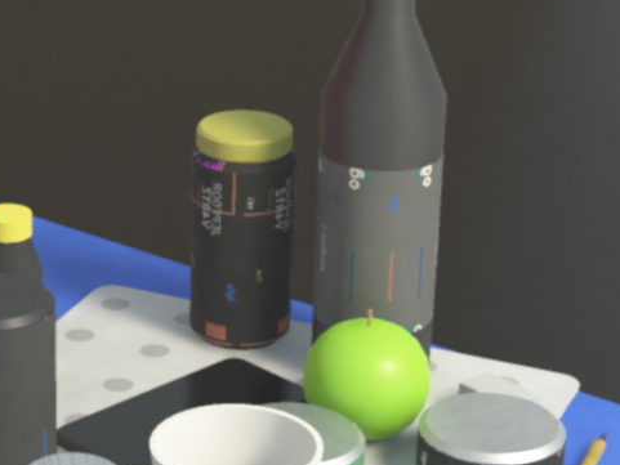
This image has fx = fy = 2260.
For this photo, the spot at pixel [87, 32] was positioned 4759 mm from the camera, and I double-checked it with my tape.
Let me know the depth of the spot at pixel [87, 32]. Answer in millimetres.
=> 4759 mm
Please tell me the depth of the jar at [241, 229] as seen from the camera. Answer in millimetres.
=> Approximately 1438 mm
